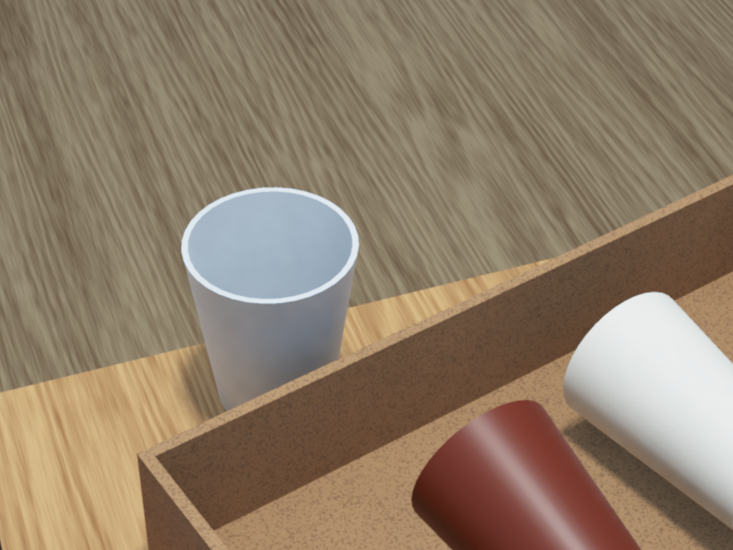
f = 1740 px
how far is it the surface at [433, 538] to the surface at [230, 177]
1.489 metres

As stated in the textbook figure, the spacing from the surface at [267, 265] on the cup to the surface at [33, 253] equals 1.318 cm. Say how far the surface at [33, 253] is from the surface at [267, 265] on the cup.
About 1.318 metres, going by the photo. Is 1.318 cm a typo?

